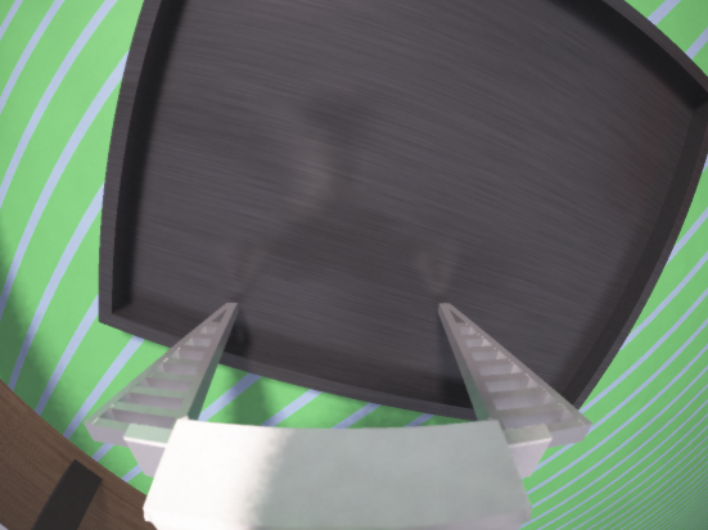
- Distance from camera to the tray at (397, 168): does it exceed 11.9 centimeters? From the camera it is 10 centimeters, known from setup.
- no
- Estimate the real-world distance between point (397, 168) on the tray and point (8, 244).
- 14.7 centimeters
